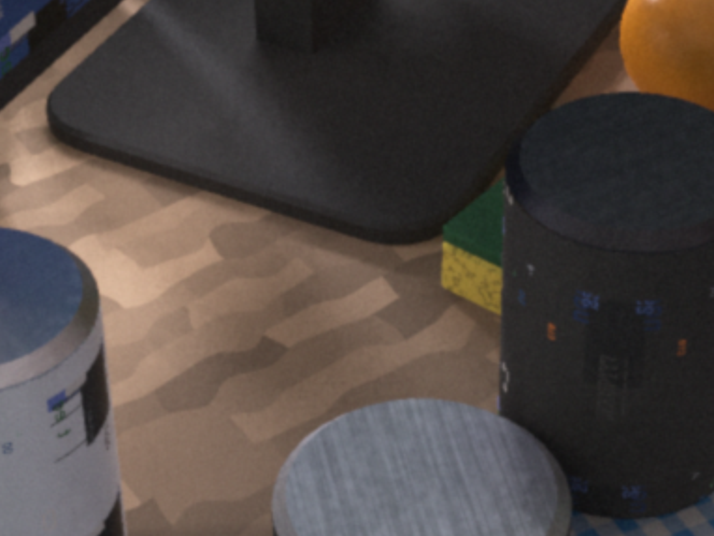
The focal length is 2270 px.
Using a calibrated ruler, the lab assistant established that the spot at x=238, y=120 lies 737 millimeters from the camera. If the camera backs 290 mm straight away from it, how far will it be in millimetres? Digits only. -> 1027
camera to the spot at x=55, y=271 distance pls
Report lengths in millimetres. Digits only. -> 521
